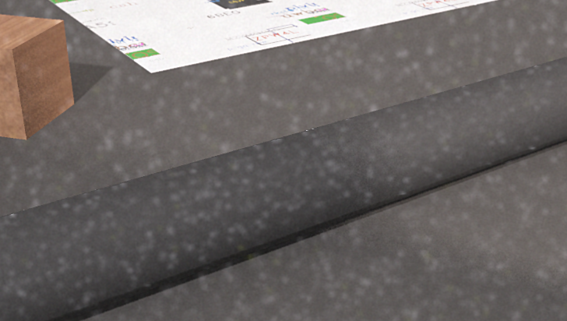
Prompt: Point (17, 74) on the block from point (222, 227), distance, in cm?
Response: 10.5

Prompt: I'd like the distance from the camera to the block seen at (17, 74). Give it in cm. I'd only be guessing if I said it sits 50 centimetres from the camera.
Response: 25.2

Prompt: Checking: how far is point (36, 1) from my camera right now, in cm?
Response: 40.1

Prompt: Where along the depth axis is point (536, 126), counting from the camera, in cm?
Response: 23.3

